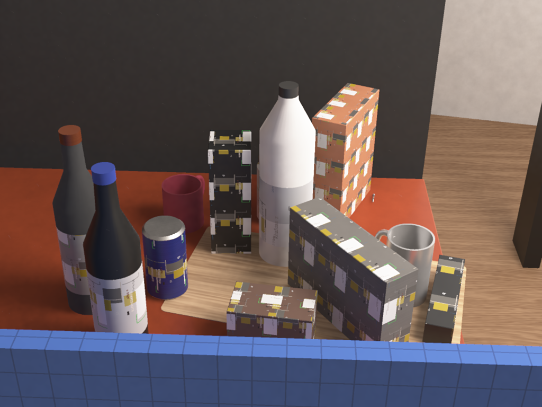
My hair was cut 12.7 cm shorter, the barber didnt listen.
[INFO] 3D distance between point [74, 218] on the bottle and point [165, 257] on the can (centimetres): 15.5
